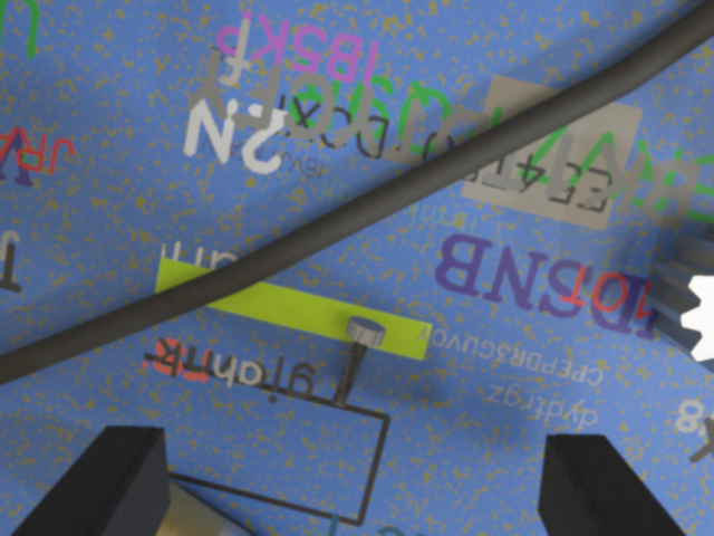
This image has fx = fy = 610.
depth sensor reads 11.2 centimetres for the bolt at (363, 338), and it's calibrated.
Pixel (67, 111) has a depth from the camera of 11.5 centimetres.
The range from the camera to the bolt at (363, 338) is 11.2 centimetres.
